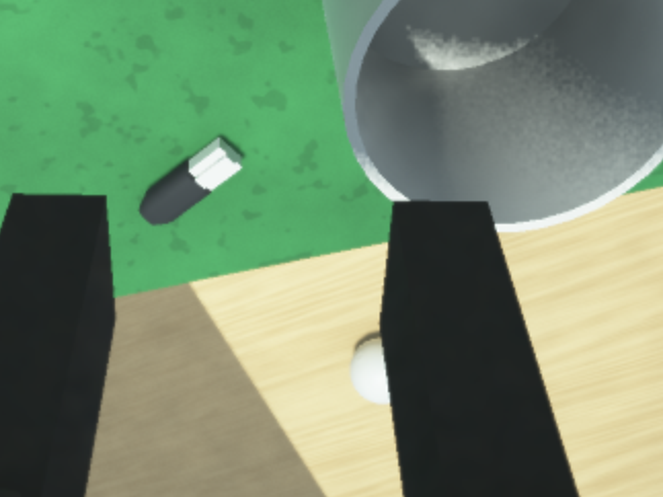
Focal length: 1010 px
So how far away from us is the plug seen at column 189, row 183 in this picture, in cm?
Approx. 35.2 centimeters.
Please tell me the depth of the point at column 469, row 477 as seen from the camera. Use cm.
Approx. 10.9 centimeters.
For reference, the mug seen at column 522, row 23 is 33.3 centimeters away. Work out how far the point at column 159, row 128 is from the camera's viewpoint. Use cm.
Approx. 35.1 centimeters.
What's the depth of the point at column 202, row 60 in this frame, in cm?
Approx. 33.5 centimeters.
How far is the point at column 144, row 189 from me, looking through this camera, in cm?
Approx. 36.8 centimeters.
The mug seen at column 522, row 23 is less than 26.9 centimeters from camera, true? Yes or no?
No.
